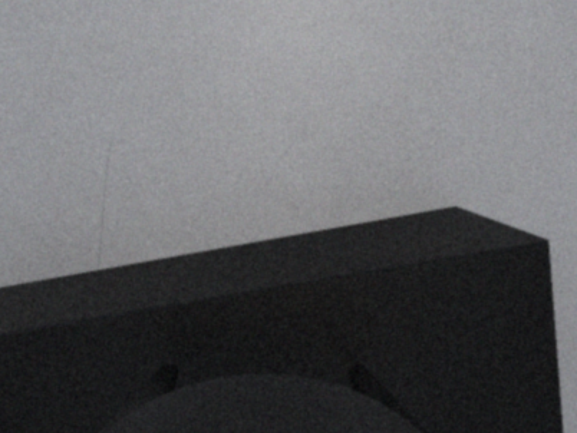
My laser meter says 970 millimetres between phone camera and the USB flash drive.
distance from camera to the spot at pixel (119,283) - 173 millimetres.
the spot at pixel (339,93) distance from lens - 195 millimetres.
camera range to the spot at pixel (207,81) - 192 millimetres.
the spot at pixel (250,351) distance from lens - 139 millimetres.
